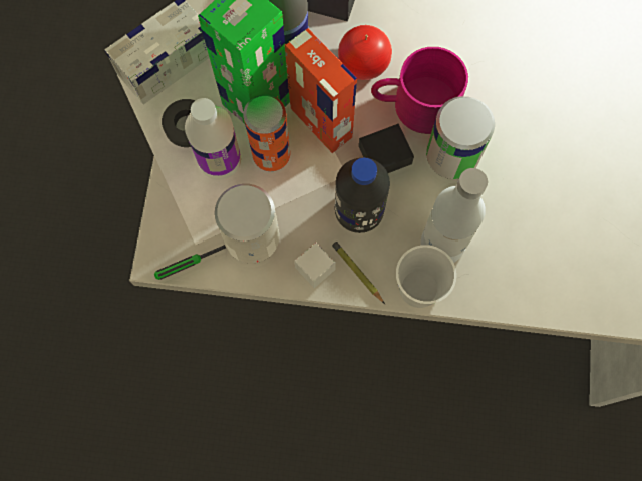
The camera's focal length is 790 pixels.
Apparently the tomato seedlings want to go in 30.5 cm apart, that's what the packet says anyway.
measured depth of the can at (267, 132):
97.1 cm
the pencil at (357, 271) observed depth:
104.6 cm
